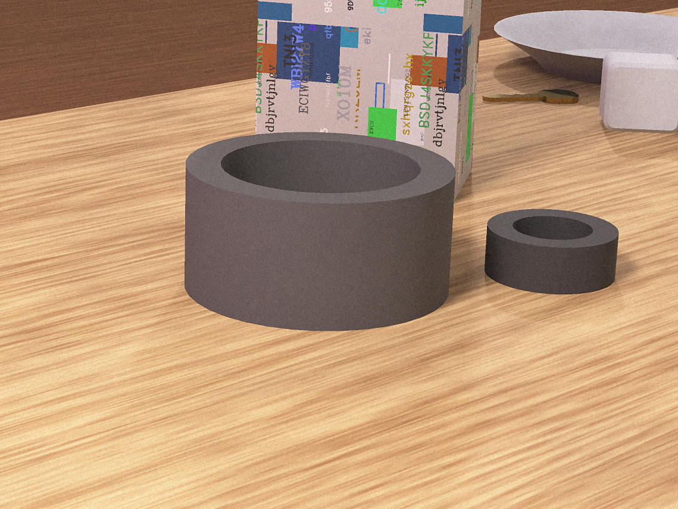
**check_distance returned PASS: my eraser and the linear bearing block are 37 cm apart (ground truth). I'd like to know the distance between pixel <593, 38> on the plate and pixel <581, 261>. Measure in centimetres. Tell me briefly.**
~47.8 cm

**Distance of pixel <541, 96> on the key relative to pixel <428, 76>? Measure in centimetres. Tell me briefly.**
Around 23 cm, point to point.

